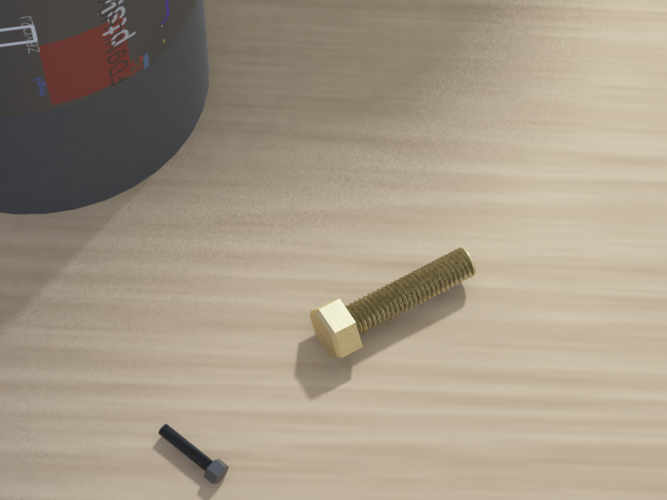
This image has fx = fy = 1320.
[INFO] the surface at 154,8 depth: 29 cm
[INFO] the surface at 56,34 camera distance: 28 cm
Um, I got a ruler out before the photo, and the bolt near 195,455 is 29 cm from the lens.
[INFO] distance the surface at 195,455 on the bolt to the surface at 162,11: 10 cm
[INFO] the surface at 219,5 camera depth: 36 cm
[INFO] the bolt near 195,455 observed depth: 29 cm
